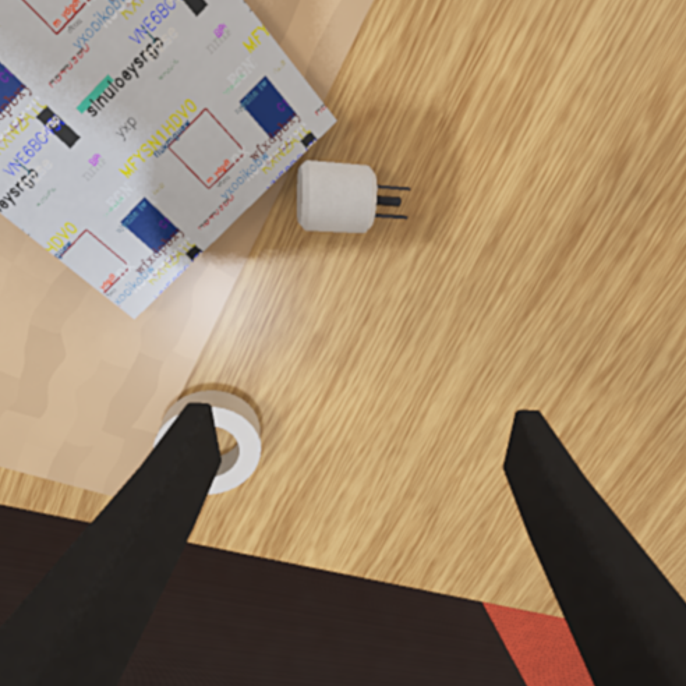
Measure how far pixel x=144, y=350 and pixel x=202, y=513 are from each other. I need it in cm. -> 10.9 centimetres
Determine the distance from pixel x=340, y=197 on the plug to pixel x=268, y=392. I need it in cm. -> 11.6 centimetres
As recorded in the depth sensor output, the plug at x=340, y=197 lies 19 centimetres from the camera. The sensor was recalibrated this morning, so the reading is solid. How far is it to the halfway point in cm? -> 9.5 centimetres
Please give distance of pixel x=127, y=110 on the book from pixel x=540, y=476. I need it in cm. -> 19.5 centimetres
